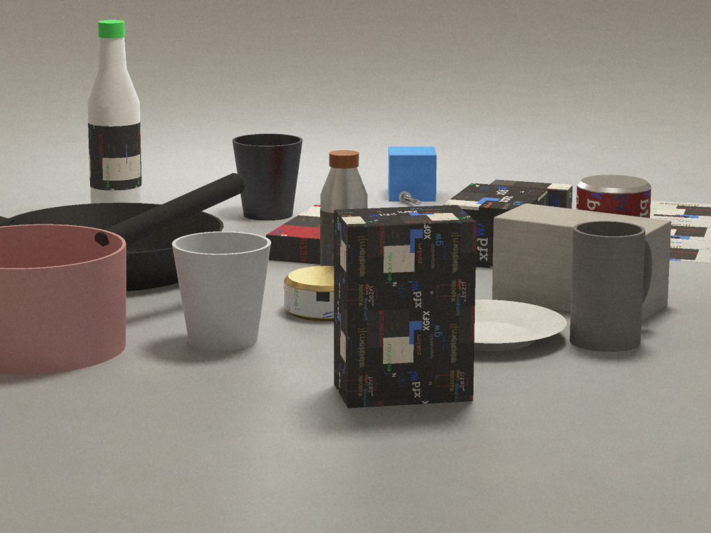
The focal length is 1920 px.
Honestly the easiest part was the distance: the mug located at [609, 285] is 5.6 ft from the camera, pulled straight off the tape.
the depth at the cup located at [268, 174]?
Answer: 7.2 ft.
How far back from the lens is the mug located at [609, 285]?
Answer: Depth: 5.6 ft.
